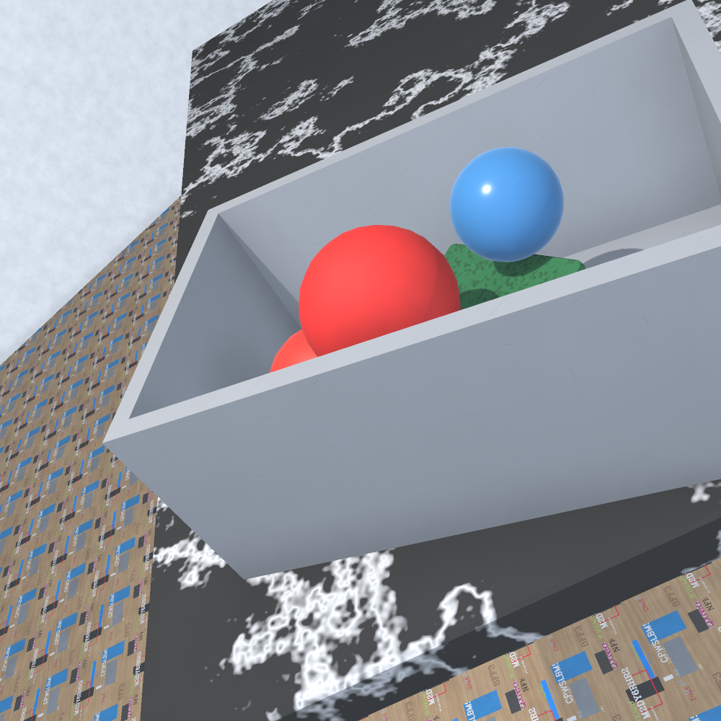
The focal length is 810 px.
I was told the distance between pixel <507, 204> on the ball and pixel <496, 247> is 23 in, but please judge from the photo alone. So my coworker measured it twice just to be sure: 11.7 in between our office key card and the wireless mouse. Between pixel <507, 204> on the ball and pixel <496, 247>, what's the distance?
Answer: It's about 0.9 in.
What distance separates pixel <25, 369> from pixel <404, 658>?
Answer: 127.1 in
